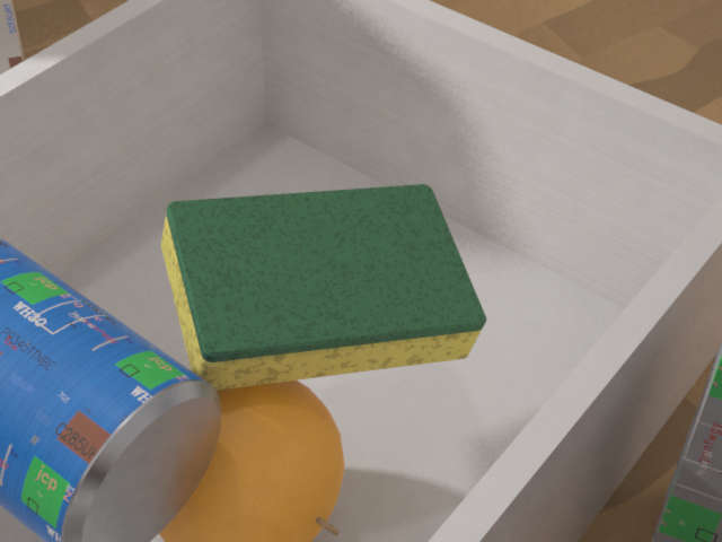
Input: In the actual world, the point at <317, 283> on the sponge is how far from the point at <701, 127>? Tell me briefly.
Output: 7.4 in
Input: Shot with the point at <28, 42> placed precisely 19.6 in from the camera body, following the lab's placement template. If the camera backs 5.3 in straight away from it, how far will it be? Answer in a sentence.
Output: That comes to 24.9 in.
